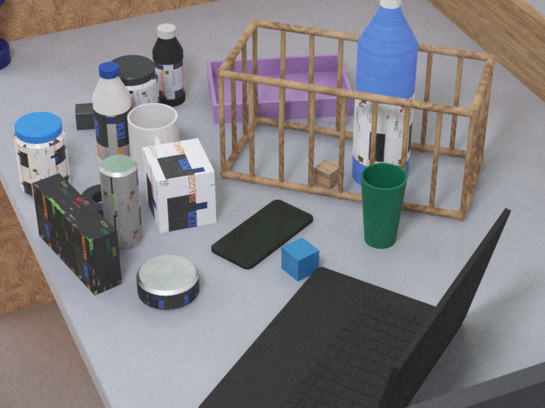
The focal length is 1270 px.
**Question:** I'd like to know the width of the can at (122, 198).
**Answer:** 0.05 m.

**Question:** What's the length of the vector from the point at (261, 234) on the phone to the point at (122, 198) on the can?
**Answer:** 0.21 m.

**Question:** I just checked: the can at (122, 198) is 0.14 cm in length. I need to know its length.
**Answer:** Roughly 0.14 m. The 0.14 cm figure must have the wrong number or unit.

